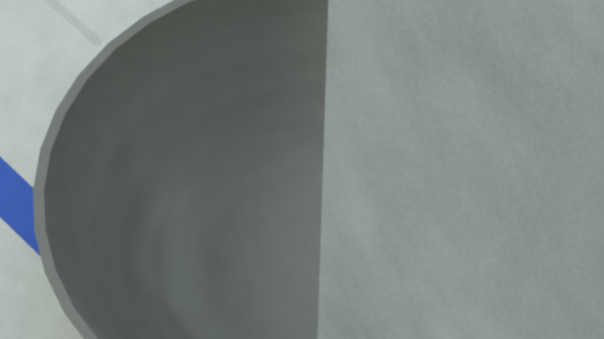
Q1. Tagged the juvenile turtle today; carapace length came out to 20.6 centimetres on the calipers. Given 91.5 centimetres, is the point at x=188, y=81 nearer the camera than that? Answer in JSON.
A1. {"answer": true}

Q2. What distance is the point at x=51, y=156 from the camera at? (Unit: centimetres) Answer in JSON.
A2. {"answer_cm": 67.5}

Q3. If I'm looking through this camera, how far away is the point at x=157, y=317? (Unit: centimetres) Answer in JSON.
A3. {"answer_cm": 68.1}

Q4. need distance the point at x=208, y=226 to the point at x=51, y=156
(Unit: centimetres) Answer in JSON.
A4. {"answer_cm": 5.4}

